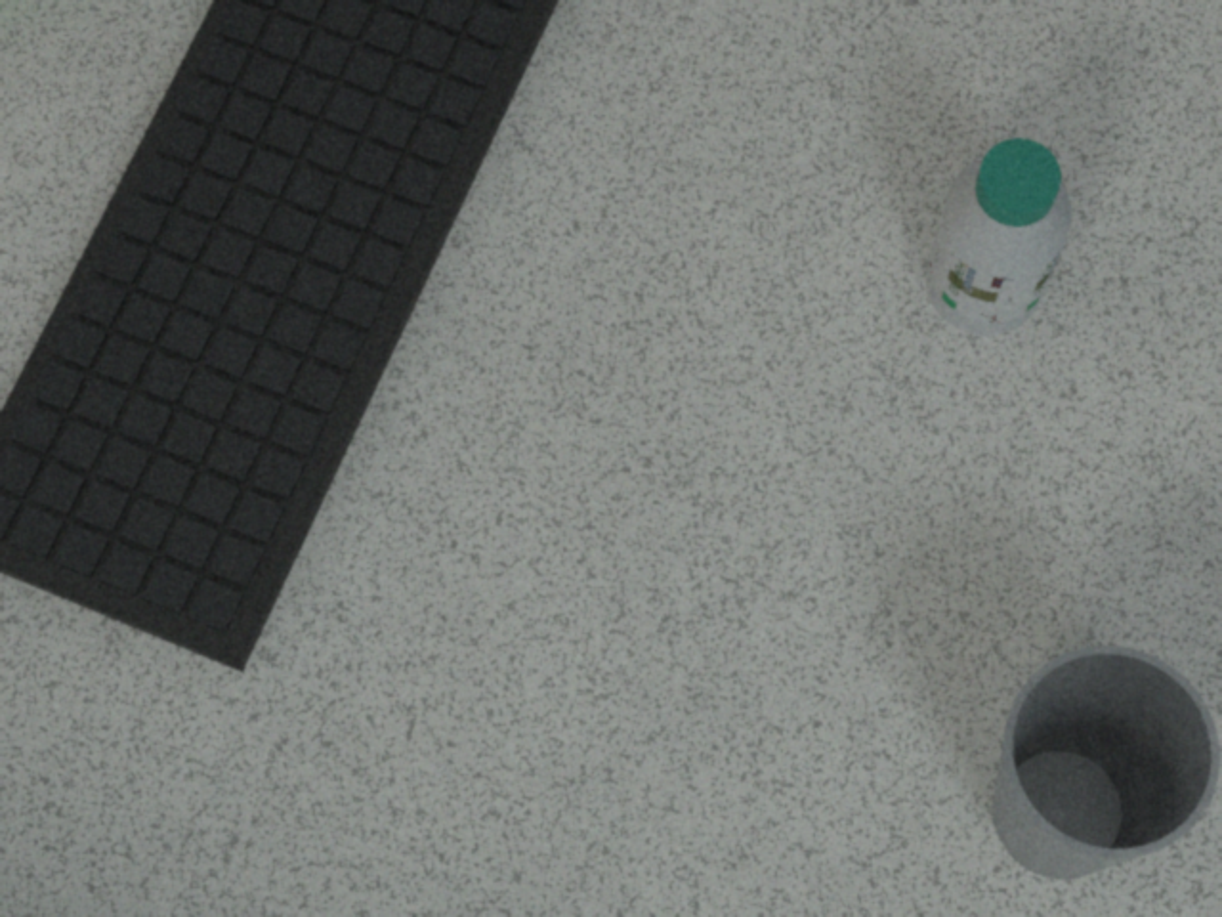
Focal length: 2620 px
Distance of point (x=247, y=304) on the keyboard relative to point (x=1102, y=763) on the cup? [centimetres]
37.5
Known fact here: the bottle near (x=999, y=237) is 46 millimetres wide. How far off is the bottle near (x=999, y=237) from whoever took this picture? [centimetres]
97.9
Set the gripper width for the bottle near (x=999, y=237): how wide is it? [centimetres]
4.6
